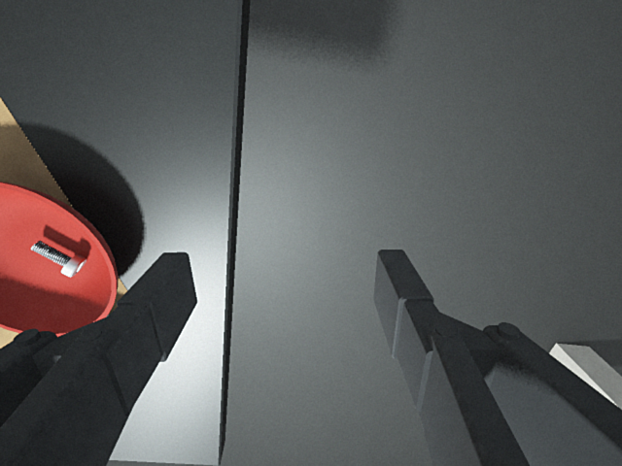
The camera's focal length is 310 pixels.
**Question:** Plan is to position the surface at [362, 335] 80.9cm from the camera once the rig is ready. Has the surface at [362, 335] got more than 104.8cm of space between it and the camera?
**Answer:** Yes.

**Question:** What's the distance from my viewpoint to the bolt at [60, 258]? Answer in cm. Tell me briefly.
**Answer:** It's roughly 20.5cm from the lens.

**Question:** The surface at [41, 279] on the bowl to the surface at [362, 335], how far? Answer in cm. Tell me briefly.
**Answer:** ~118.3cm

